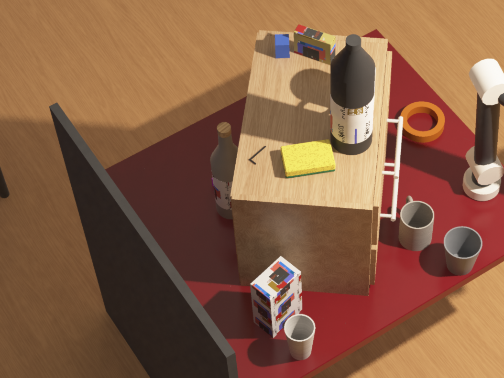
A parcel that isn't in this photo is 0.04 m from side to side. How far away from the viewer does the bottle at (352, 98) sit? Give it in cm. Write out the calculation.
Actual size ≈ 8.6 cm
Endpoints: (330, 94), (374, 94)
Apparent size = 374 − 330 = 44 px
Focal length ≈ 1330 px
Distance from the camera = focal length × actual size / apparent size = 1330 × 8.6 / 44 = 260.0 cm
